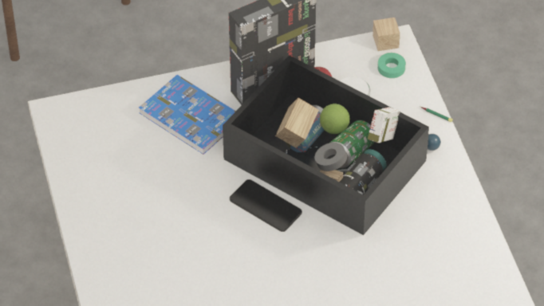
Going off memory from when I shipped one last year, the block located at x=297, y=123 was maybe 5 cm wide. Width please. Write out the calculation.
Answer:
Distance ≈ 433.7 cm
Opposite edges: (285, 117), (309, 128)
Apparent size = sqrt((309 - 285)^2 + (128 - 117)^2) = 26 px
Focal length ≈ 1950 px
True size = distance * apparent size / focal length = 433.7 * 26 / 1950 = 5.8 cm
